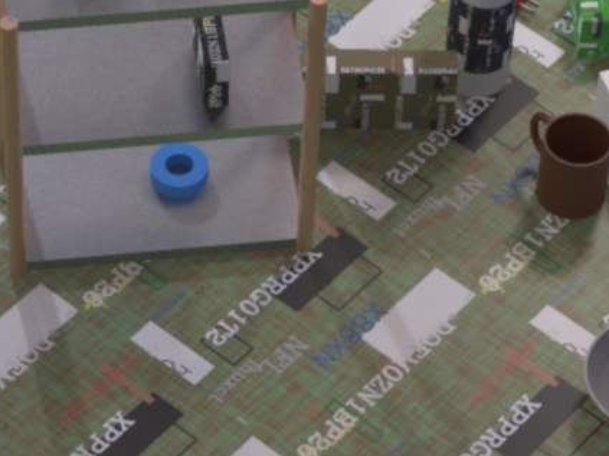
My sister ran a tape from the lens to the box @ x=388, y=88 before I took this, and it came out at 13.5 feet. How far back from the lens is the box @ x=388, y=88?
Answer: You said it's 13.5 feet.
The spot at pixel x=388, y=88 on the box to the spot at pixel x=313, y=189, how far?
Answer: 0.7 feet
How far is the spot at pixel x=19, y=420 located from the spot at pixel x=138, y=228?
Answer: 0.9 feet
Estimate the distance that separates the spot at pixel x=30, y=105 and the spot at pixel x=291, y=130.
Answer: I get 0.9 feet.
